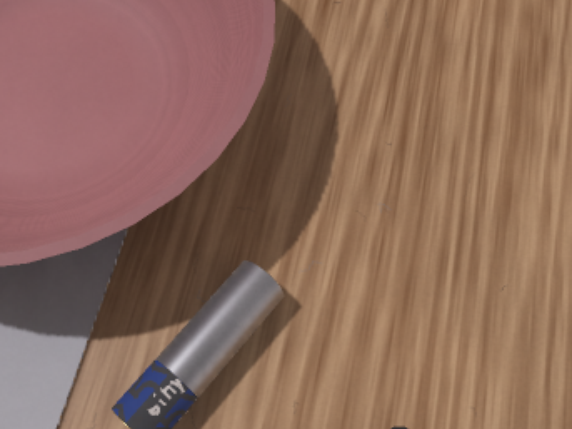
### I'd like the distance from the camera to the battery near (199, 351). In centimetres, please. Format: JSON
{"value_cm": 14.8}

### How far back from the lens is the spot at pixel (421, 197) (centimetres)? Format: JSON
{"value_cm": 18.5}

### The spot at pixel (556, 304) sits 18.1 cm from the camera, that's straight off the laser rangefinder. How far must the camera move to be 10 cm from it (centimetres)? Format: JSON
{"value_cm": 8.1}

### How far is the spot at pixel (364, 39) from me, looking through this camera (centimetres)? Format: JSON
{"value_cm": 21.3}

